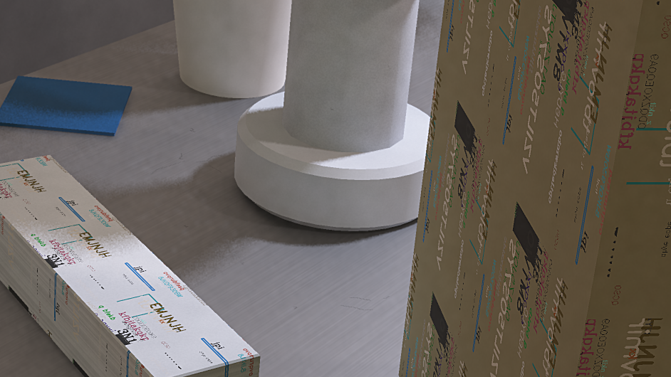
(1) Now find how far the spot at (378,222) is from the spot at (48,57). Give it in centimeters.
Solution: It comes to 72.6cm.
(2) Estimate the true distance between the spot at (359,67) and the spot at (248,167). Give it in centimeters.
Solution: Roughly 8cm.
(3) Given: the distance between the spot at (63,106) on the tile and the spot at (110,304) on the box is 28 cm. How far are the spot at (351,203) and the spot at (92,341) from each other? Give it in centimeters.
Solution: It comes to 18.9cm.
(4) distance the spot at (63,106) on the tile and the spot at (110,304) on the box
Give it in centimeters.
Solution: I get 28cm.
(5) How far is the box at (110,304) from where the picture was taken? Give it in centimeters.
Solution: 68.3cm.
